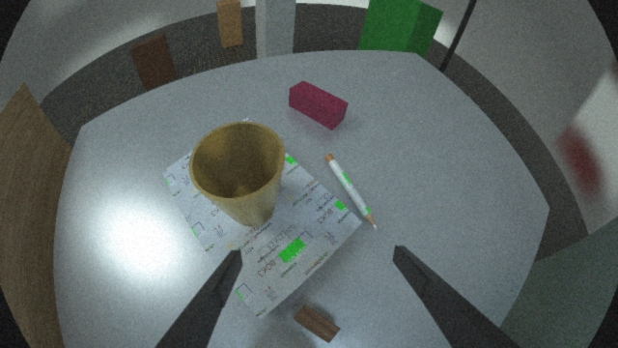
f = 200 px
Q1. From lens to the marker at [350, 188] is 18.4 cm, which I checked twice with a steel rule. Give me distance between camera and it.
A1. 18.4 cm

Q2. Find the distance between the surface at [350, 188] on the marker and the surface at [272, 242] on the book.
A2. 8.4 cm

